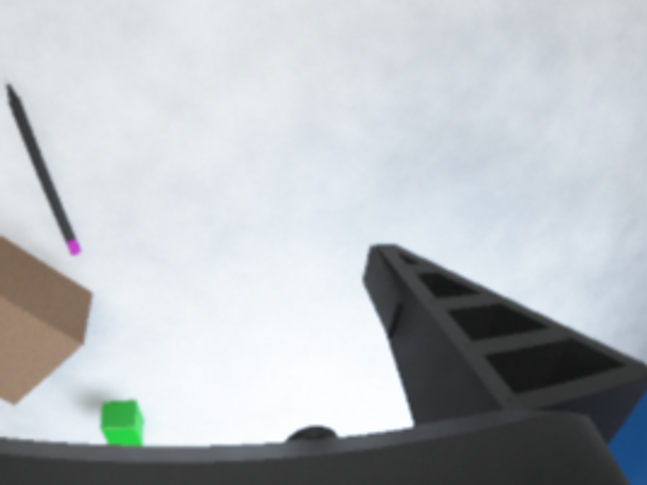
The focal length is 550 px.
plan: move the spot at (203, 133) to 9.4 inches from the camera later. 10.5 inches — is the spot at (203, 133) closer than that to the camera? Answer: no
